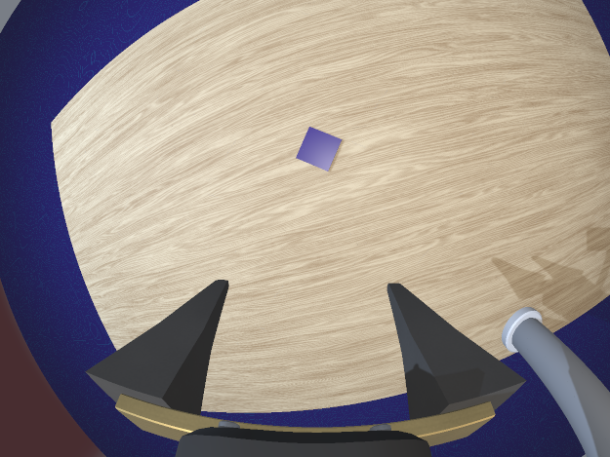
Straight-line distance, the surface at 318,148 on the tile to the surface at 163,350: 32.1 cm.
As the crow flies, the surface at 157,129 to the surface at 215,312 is 40.9 cm.
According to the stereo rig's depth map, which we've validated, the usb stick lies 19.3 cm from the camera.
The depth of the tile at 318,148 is 34.8 cm.
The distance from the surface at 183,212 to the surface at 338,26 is 38.3 cm.
